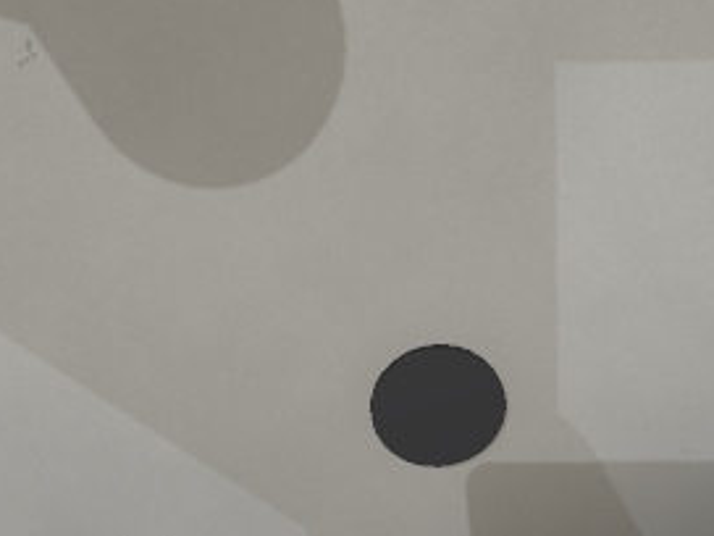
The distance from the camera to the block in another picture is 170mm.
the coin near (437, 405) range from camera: 108mm.
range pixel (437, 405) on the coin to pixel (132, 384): 45mm.
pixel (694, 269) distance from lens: 105mm.
